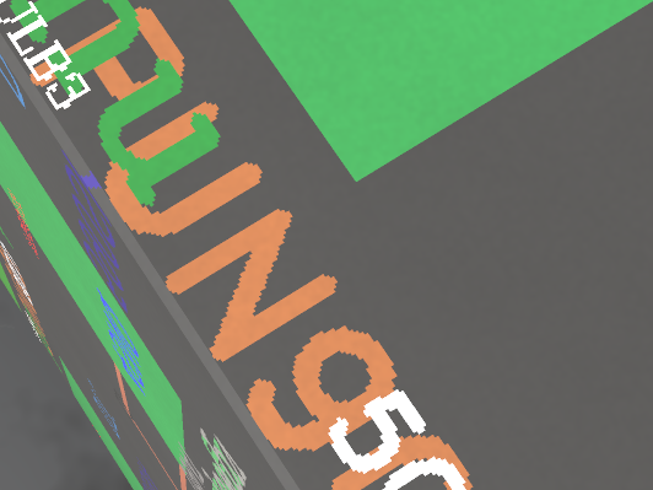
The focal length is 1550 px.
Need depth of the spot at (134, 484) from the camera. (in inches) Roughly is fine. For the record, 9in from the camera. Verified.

9in

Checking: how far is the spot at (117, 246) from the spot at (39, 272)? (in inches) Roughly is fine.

3in

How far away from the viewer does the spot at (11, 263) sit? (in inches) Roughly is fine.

8in

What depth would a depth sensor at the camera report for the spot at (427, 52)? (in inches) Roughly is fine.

4in

